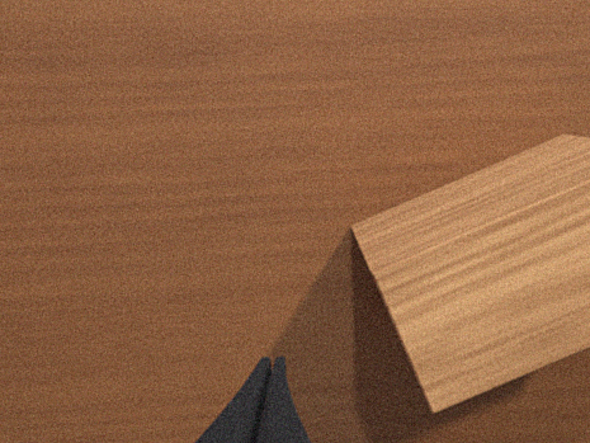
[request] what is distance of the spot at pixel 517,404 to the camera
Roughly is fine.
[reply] About 31 cm
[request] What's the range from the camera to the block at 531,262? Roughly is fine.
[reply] About 21 cm
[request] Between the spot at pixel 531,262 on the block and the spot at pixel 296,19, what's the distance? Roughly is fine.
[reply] About 15 cm
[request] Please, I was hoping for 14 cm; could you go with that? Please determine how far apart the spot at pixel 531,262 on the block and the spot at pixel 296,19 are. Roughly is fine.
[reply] About 15 cm
